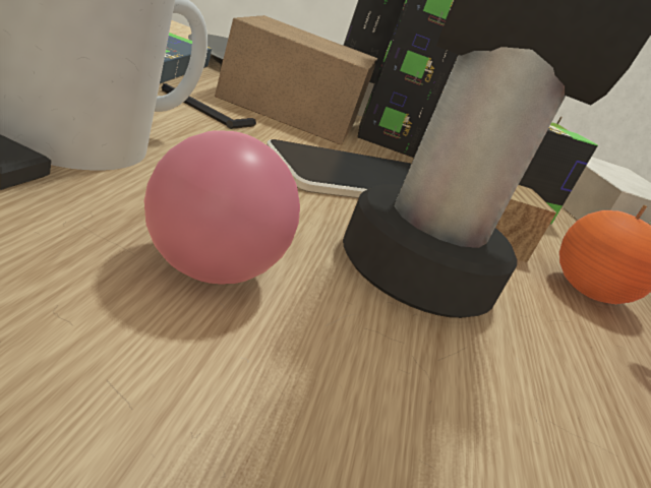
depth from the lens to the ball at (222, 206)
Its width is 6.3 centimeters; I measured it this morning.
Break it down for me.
True span ≈ 6.3 cm (your figure)
Opposite edges: (144, 206), (299, 206)
Span in the image = 299 − 144 = 155 px
Focal length ≈ 540 px
Depth = focal length × true span / span in the image = 540 × 6.3 / 155 = 21.9 cm
